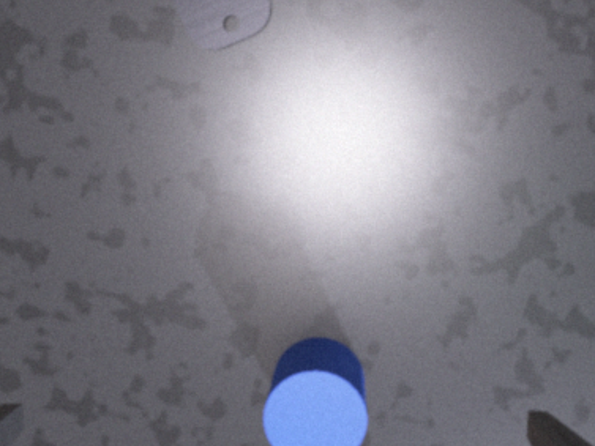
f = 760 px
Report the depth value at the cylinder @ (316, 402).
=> Somewhere near 6.9 inches.
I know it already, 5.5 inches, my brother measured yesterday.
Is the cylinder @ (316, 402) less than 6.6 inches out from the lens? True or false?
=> true
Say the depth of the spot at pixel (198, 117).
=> 5.9 inches from the camera.
